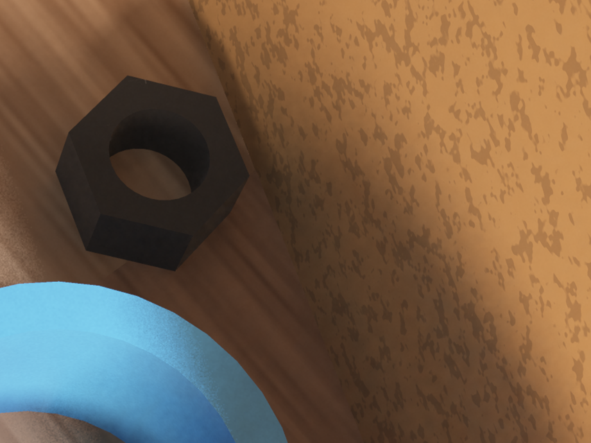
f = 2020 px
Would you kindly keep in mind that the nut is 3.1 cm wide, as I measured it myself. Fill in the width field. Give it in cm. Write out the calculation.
Physical size ~ 3.1 cm, as given
No estimate is needed, so the answer is 3.1 cm.
